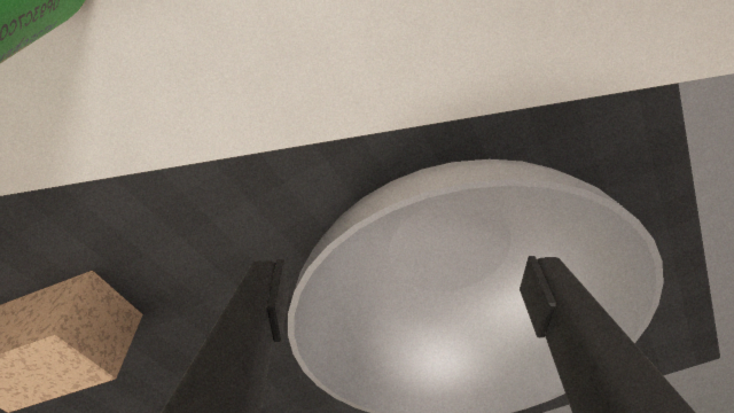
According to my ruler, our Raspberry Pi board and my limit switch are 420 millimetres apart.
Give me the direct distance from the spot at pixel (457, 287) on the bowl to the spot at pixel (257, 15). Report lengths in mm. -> 192
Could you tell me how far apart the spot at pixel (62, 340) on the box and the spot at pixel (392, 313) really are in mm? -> 181
